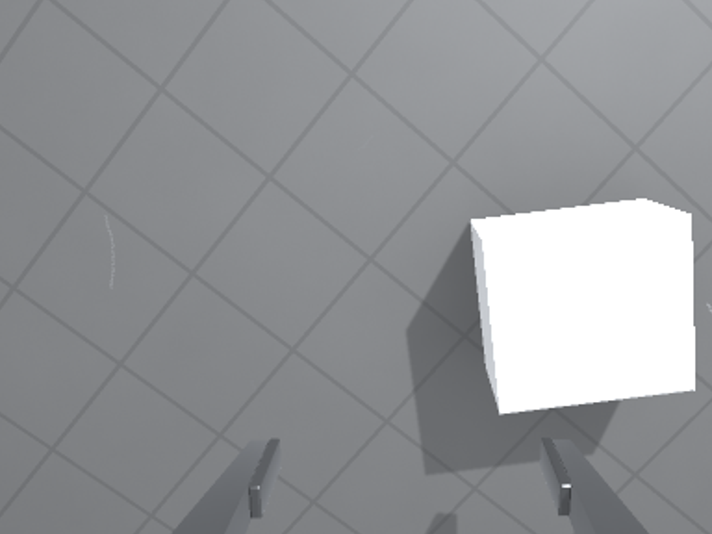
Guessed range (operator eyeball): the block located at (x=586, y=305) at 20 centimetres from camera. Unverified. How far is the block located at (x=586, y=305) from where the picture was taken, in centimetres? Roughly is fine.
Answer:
14
